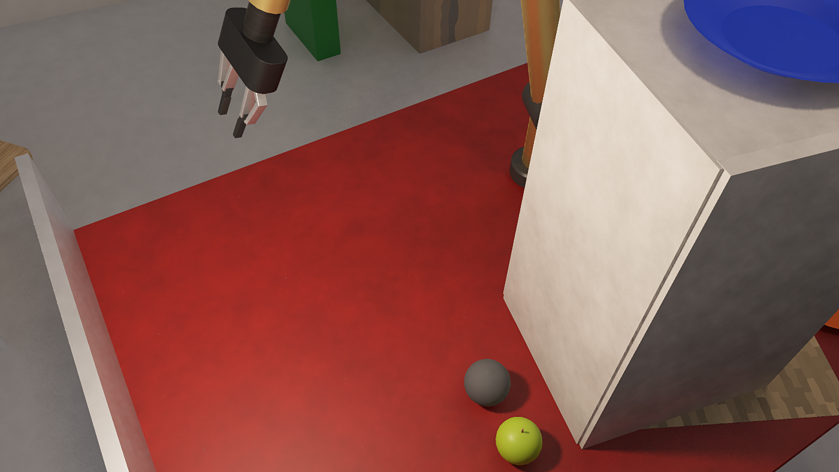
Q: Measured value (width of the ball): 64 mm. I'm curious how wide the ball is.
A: 64 mm
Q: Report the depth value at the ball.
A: approx. 894 mm
